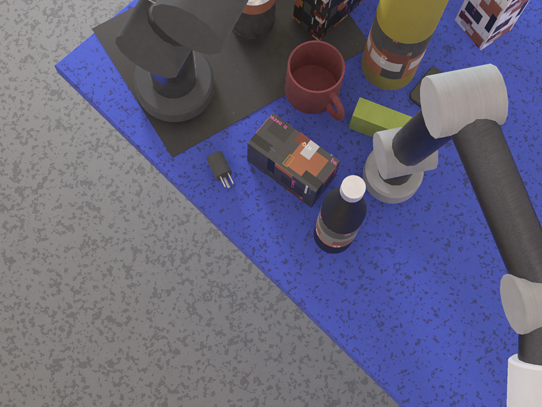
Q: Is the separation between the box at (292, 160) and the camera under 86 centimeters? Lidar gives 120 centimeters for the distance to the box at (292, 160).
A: no
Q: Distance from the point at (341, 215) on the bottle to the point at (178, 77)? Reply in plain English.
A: In the real scene, the point at (341, 215) on the bottle and the point at (178, 77) are separated by 33 centimeters, point to point.
